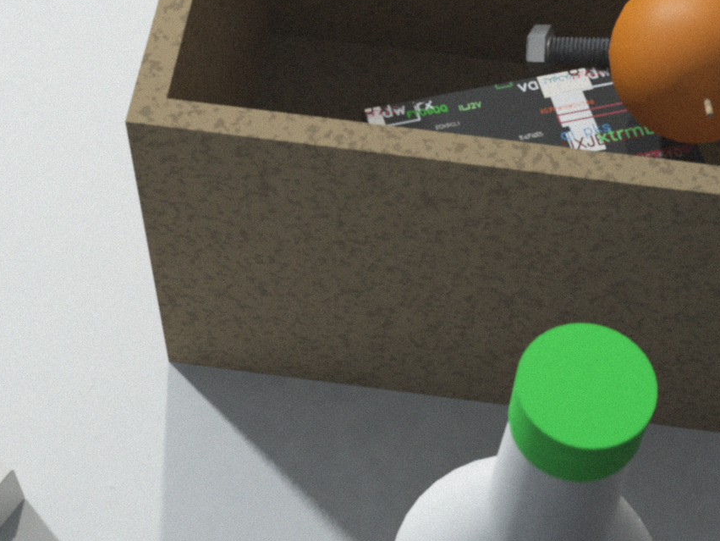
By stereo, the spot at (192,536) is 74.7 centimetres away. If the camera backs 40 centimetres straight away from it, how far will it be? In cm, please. 114.7 centimetres
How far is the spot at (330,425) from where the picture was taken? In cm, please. approximately 78 centimetres
